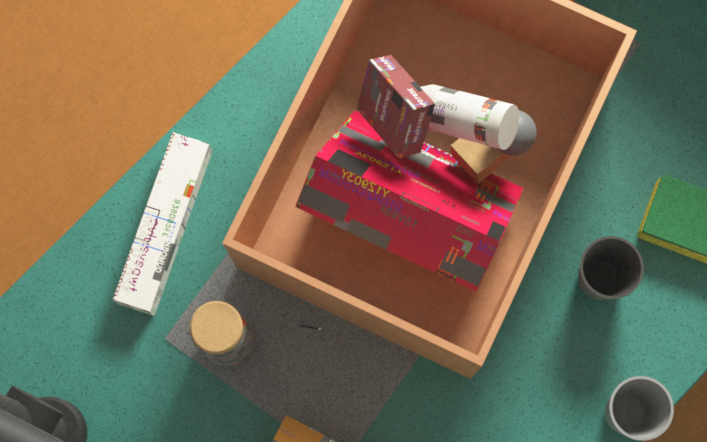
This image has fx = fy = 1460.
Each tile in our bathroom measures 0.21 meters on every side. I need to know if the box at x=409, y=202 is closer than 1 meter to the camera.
no

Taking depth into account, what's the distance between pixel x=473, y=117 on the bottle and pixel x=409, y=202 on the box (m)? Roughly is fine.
0.1 meters

